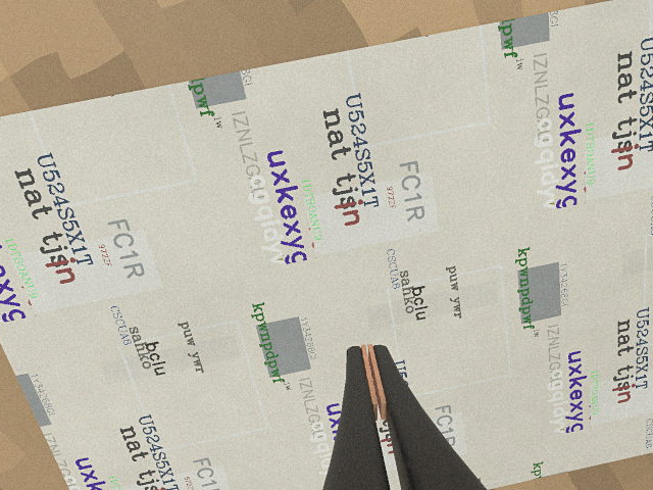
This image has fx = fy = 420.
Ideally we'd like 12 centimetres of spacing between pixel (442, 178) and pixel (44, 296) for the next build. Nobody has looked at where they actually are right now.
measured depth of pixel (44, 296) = 16.8 centimetres.
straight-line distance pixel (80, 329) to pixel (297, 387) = 9.2 centimetres.
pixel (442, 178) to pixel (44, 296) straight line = 16.2 centimetres.
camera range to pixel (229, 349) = 17.8 centimetres.
